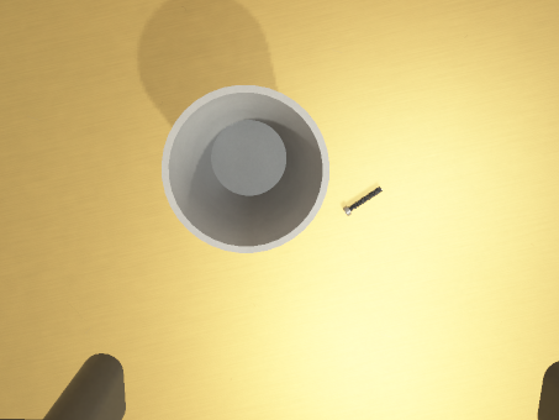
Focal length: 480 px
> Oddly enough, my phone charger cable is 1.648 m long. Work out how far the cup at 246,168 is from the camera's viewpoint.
That's 0.28 m.
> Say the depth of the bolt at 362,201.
About 0.286 m.
